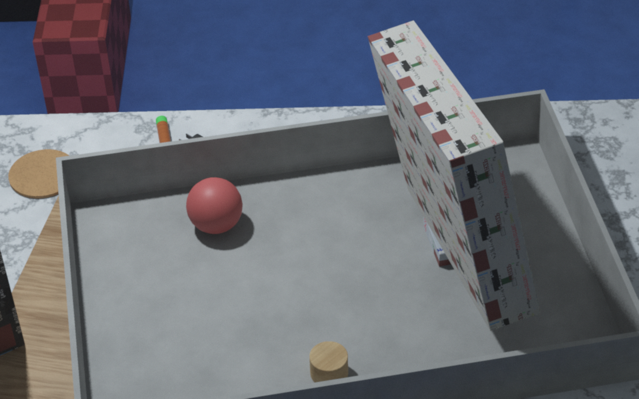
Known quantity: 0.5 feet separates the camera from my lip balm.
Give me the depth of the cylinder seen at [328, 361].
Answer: 5.2 feet
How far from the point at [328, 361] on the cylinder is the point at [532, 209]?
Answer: 1.2 feet
